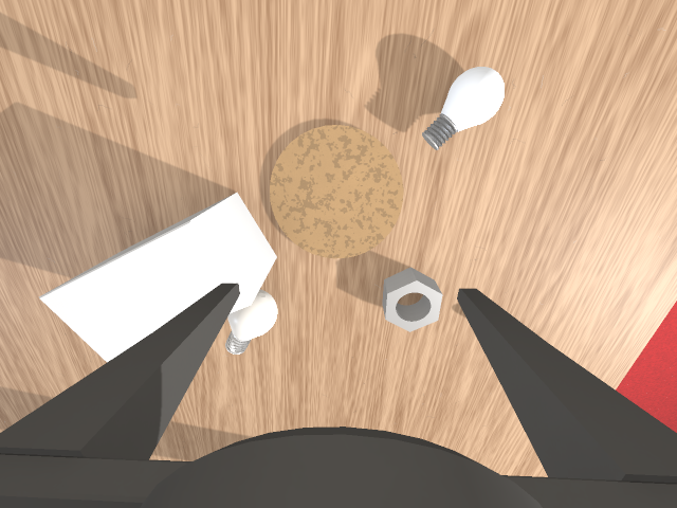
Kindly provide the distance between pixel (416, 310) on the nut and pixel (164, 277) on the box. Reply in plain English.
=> The Euclidean distance from pixel (416, 310) on the nut to pixel (164, 277) on the box measures 169 millimeters.
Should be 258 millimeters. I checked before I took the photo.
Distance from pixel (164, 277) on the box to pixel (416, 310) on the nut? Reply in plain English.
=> Going straight from pixel (416, 310) on the nut to pixel (164, 277) on the box covers 258 millimeters.
